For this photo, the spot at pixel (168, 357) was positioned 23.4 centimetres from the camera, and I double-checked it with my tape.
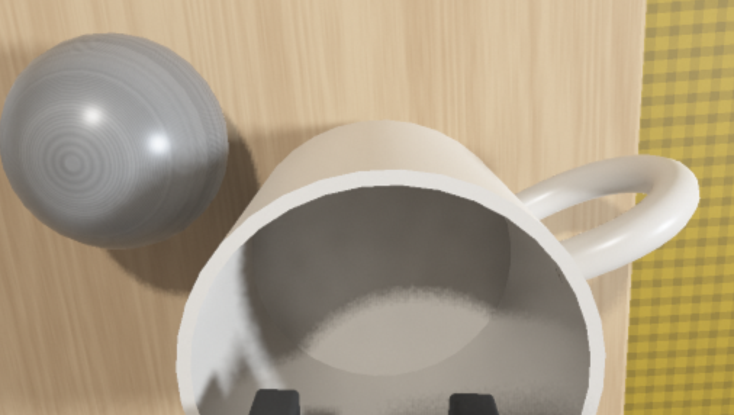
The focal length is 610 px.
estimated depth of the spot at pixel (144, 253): 22.3 centimetres.
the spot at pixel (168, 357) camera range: 23.4 centimetres.
